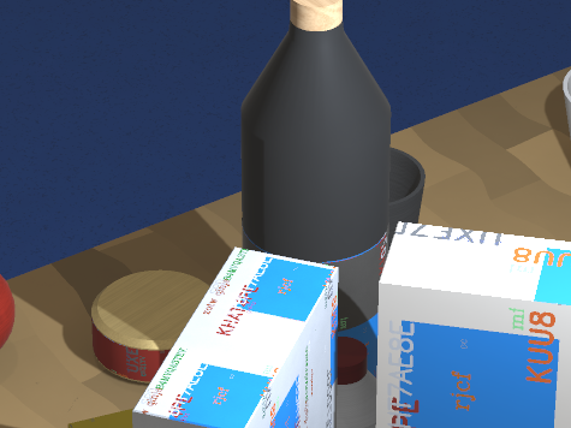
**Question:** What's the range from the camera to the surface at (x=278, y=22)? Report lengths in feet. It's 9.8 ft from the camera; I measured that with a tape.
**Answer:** 9.8 ft

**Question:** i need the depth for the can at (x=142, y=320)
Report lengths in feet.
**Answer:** roughly 5.4 ft

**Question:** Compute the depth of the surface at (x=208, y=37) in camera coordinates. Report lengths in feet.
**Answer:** roughly 9.7 ft

